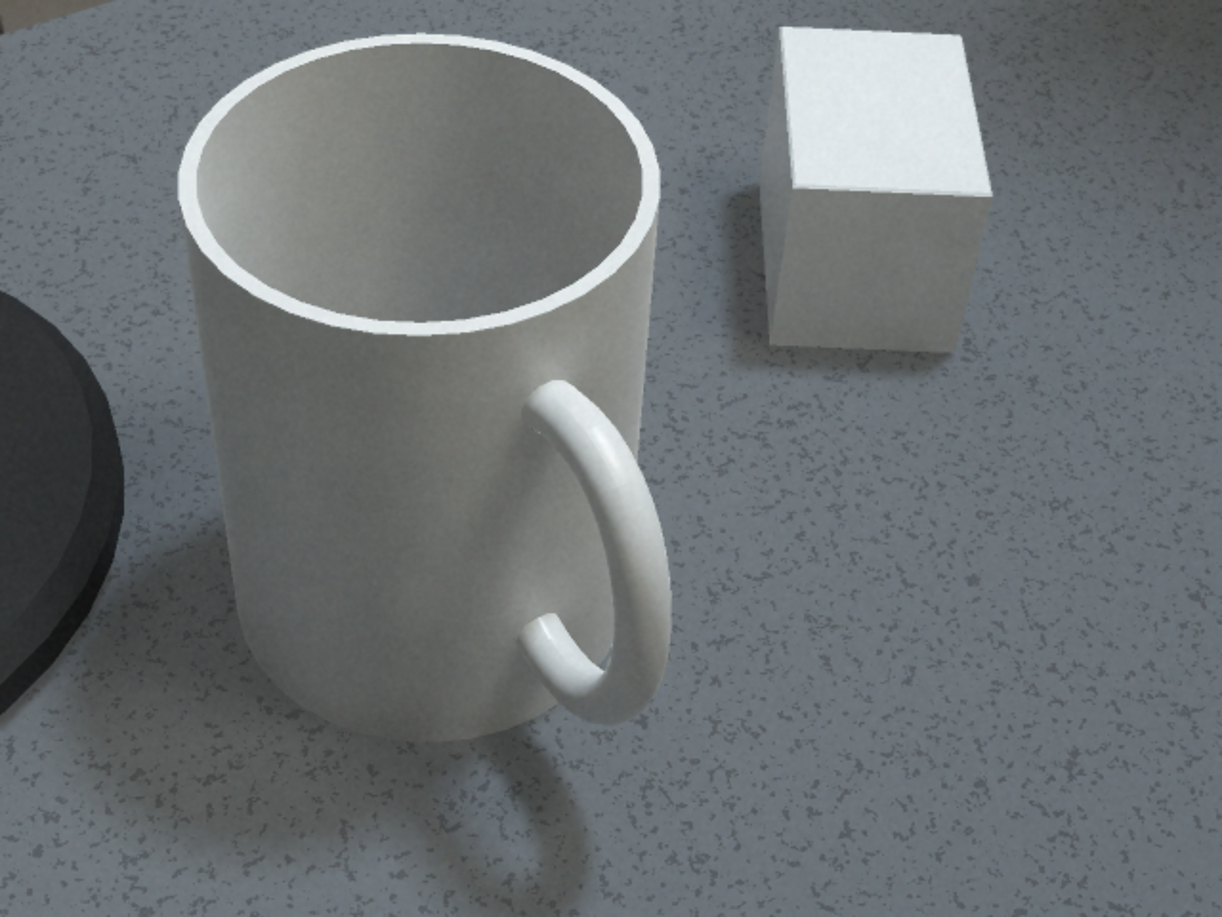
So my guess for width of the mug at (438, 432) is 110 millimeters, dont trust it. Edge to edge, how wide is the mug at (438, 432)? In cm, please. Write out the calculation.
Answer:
Distance from the camera: about 35.5 cm
Endpoints: (206, 394), (643, 382)
Size in pixels = sqrt((643 - 206)^2 + (394 - 382)^2) = 437 px
Focal length: about 1960 px
True size = distance from the camera * size in pixels / focal length = 35.5 * 437 / 1960 = 7.9 cm
